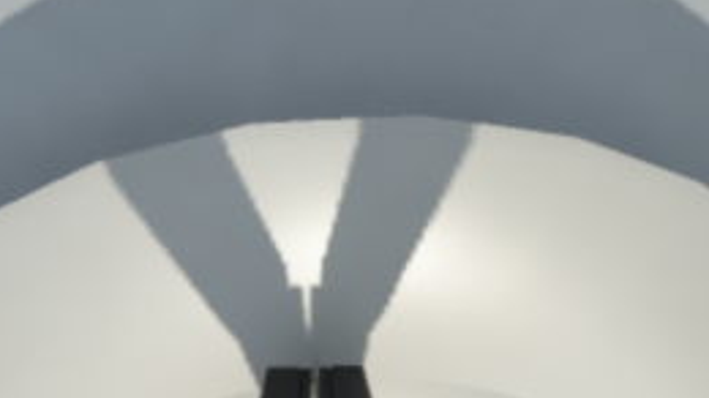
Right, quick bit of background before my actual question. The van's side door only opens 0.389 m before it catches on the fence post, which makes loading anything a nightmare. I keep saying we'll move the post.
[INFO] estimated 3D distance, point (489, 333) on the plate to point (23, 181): 0.077 m
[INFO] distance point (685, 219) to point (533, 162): 0.025 m
